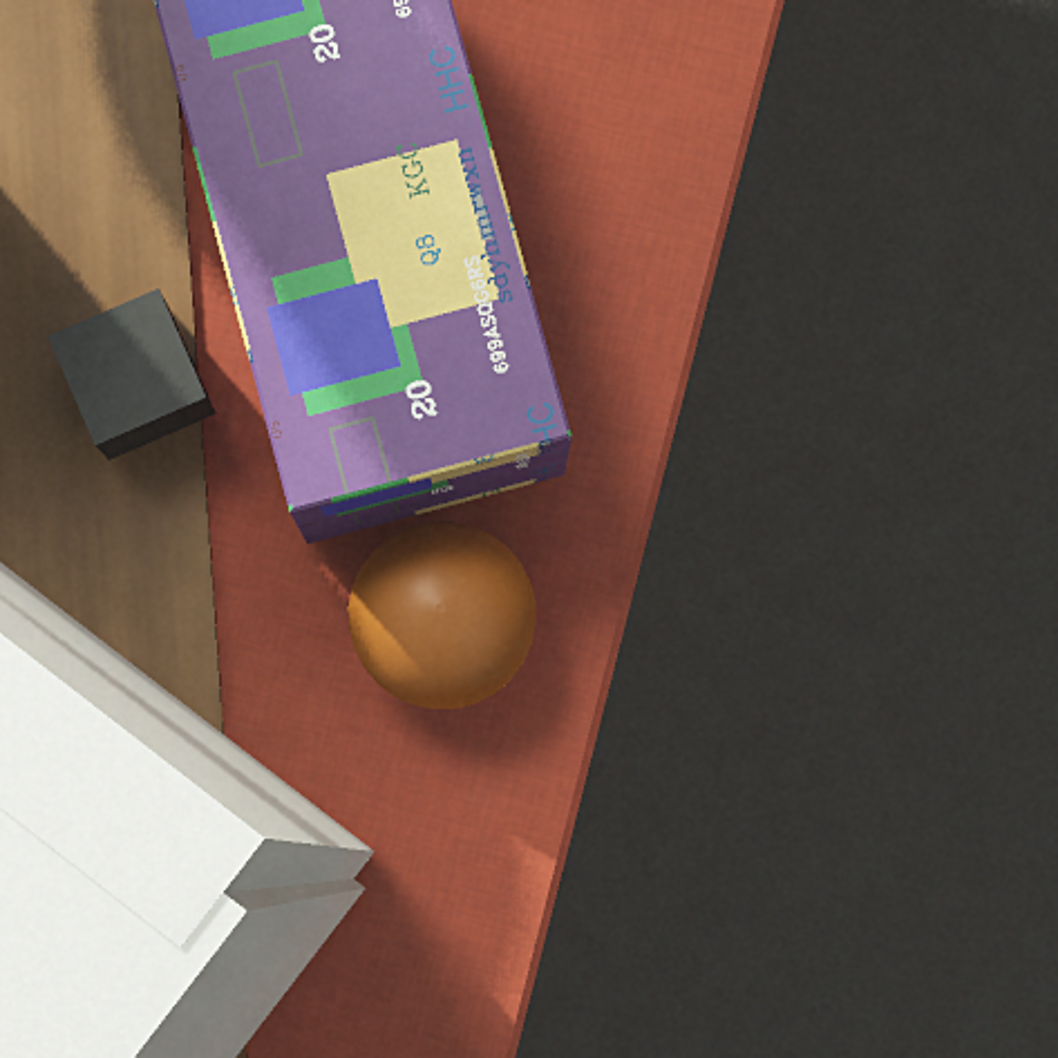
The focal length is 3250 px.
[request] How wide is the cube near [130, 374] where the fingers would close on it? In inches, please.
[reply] 1.1 inches.
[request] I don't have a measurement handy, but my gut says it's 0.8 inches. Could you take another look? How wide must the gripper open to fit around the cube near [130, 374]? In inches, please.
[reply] 1.1 inches.
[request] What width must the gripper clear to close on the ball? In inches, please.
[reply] 1.6 inches.
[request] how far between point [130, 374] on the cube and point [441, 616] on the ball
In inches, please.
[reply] 3.6 inches.
